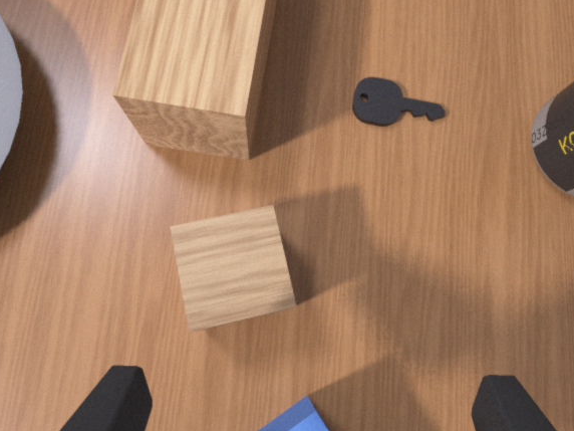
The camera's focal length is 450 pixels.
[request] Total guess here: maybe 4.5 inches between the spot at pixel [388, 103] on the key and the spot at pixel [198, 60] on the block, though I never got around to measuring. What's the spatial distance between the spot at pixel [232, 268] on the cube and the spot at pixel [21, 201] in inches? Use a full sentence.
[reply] The Euclidean distance from the spot at pixel [232, 268] on the cube to the spot at pixel [21, 201] measures 4 inches.
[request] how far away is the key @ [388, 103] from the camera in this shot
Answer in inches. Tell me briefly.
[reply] The key @ [388, 103] sits 8.1 inches from the camera.
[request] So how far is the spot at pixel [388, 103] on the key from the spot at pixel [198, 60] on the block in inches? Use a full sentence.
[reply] As the crow flies, the spot at pixel [388, 103] on the key to the spot at pixel [198, 60] on the block is 3.5 inches.
